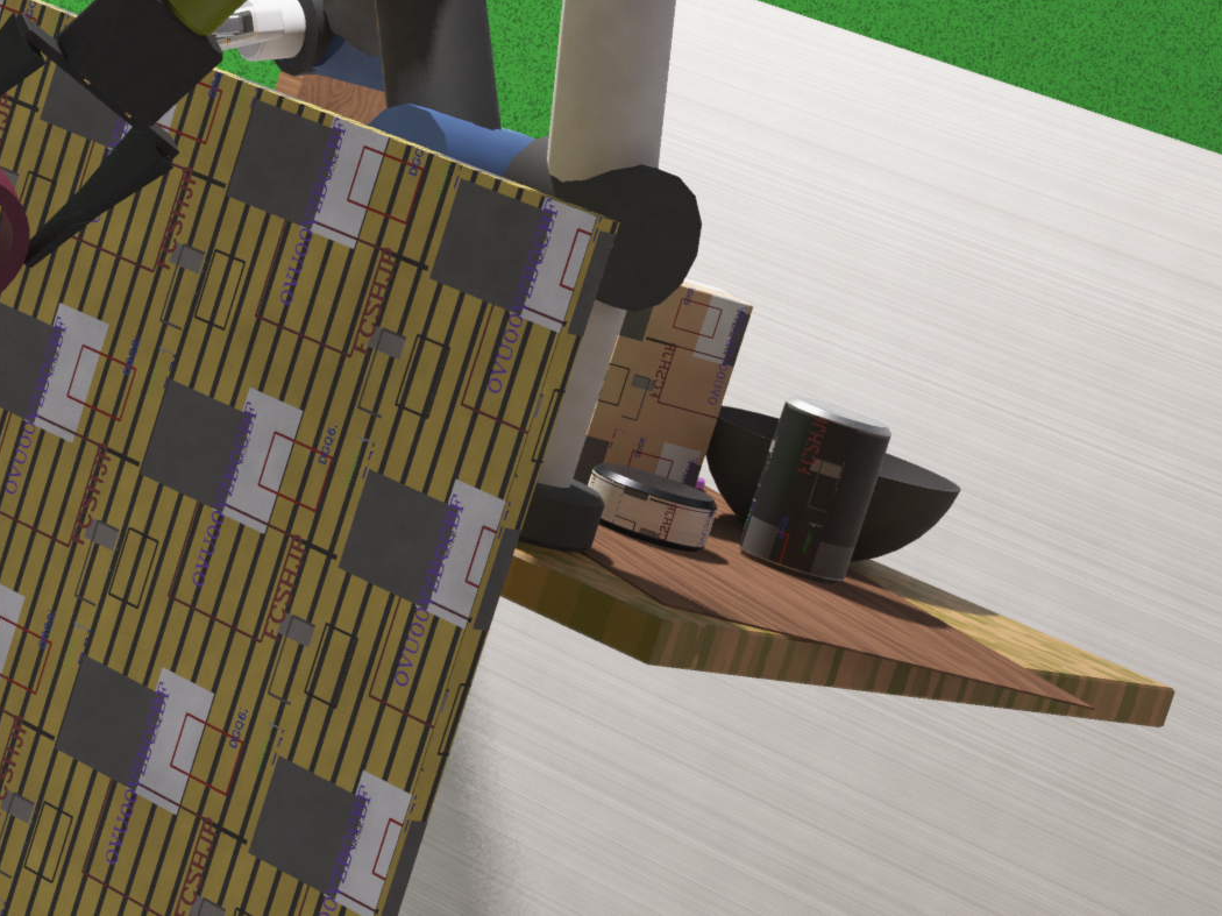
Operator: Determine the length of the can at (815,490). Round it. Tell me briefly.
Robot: Somewhere around 12 cm.
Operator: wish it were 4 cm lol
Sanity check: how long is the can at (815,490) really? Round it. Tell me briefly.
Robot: around 12 cm
